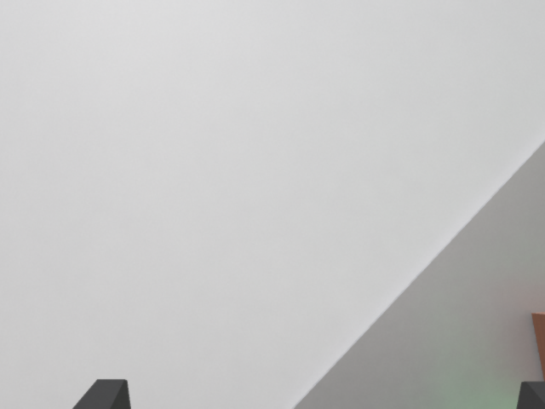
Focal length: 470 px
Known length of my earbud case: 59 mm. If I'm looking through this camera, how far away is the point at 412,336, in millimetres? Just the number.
131
